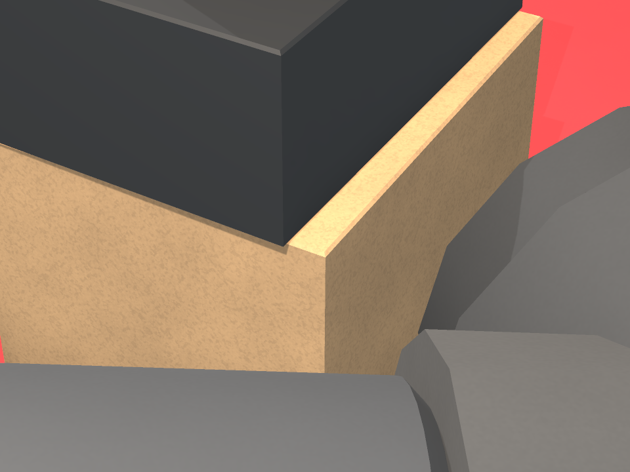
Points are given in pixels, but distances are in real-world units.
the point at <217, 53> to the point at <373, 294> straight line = 89 millimeters
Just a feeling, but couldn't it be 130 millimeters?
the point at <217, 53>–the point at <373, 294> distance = 89 millimeters
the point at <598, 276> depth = 210 millimeters
